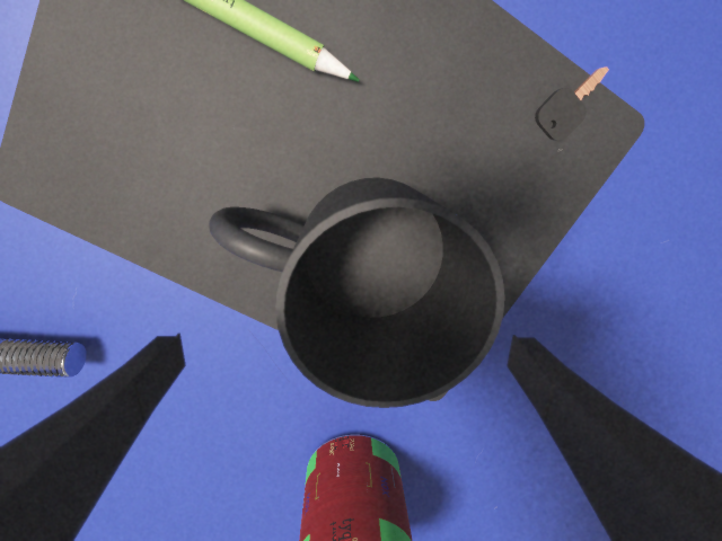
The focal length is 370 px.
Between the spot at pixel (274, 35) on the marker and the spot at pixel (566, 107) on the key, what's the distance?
approx. 150 millimeters

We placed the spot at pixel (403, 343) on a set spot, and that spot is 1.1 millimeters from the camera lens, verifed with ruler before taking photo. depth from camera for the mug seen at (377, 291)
approx. 219 millimeters

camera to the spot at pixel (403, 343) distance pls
1.1 millimeters can't be right. It looks like about 191 millimeters.

